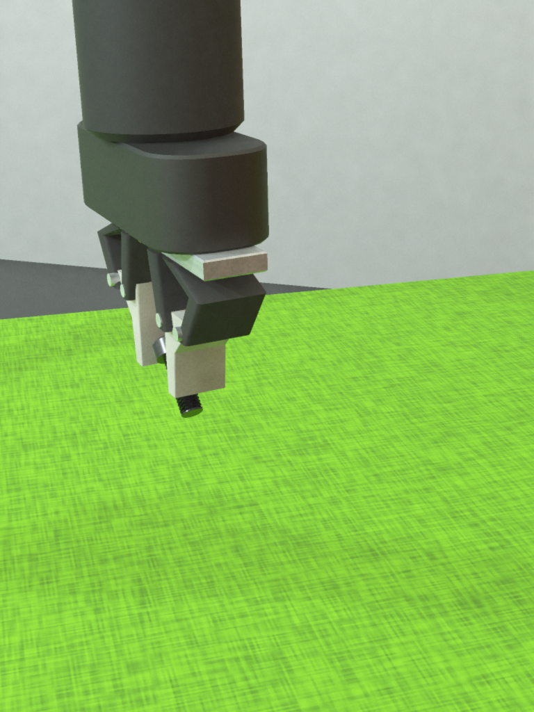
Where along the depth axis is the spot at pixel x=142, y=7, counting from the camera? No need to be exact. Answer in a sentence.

The spot at pixel x=142, y=7 sits 29 centimeters from the camera.

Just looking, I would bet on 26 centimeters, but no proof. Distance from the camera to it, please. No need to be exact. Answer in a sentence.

The distance from the camera to the spot at pixel x=142, y=7 is 29 centimeters.

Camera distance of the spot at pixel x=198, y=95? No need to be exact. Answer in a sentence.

The depth at the spot at pixel x=198, y=95 is 30 centimeters.

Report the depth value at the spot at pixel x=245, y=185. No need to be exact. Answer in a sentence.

The range from the camera to the spot at pixel x=245, y=185 is 29 centimeters.

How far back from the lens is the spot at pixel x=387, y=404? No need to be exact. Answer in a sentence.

The range from the camera to the spot at pixel x=387, y=404 is 72 centimeters.

